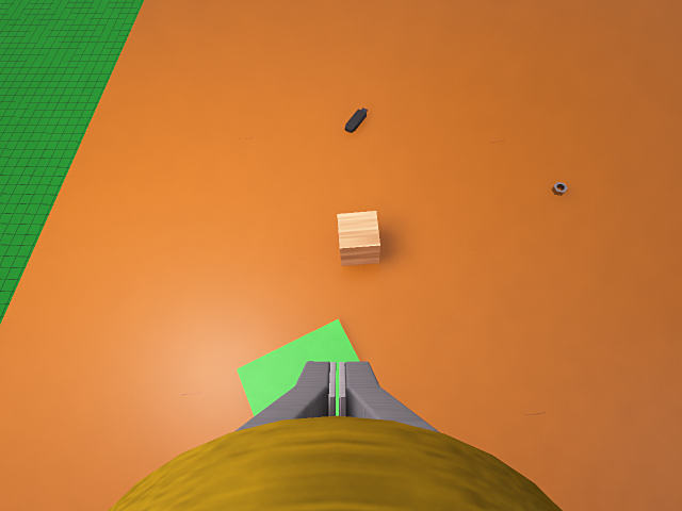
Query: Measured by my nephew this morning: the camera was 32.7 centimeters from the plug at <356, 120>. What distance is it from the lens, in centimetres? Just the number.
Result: 32.7
